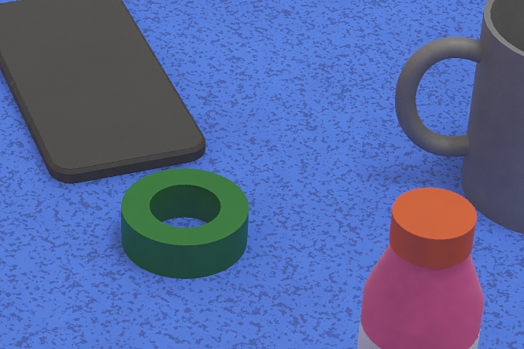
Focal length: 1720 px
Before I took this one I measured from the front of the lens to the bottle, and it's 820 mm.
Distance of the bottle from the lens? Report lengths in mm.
Relative to the camera, the bottle sits at a depth of 820 mm.
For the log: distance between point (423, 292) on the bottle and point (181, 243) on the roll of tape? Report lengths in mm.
The distance from point (423, 292) on the bottle to point (181, 243) on the roll of tape is 237 mm.
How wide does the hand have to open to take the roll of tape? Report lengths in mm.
Edge to edge, the roll of tape spans 75 mm.
